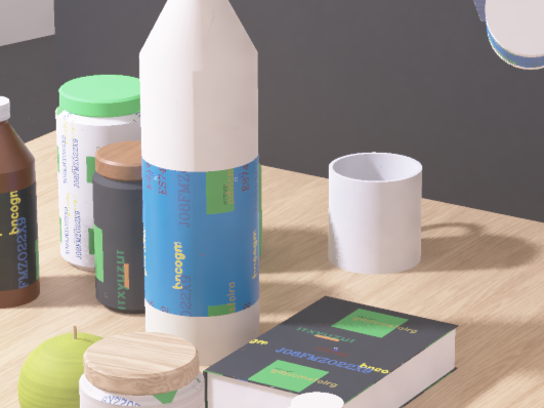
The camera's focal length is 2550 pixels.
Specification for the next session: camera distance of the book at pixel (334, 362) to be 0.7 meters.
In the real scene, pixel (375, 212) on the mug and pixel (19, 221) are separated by 0.29 meters, point to point.
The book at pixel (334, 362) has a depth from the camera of 1.85 meters.
